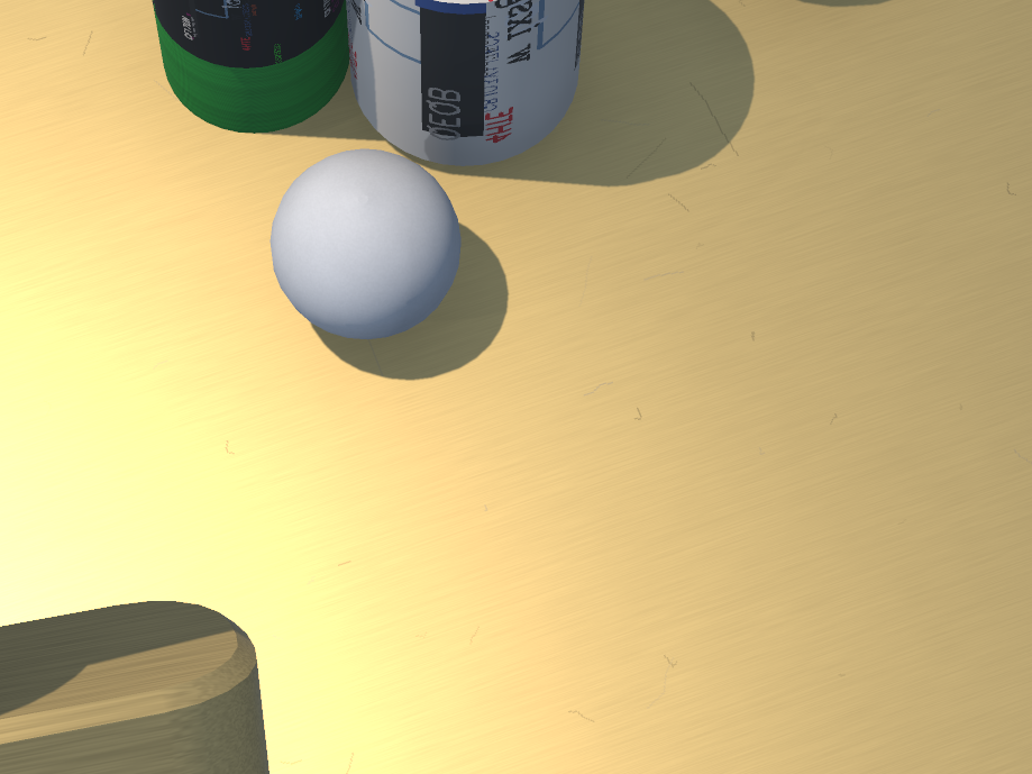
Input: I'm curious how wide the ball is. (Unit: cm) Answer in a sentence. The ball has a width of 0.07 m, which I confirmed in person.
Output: It's 7 centimeters, as stated.
